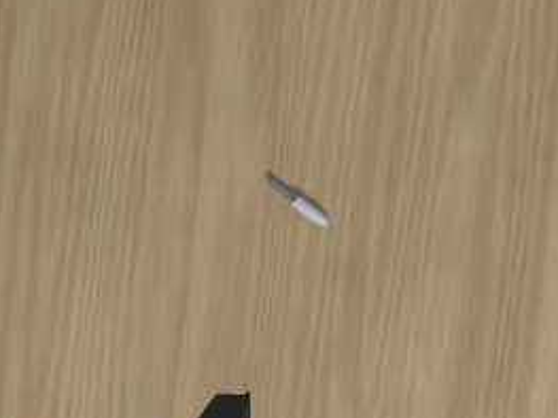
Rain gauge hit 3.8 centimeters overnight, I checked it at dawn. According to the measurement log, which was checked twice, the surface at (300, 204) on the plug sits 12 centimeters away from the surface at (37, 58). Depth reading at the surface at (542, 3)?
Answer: 27.1 centimeters.
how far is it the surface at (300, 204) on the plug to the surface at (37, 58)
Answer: I get 12 centimeters.
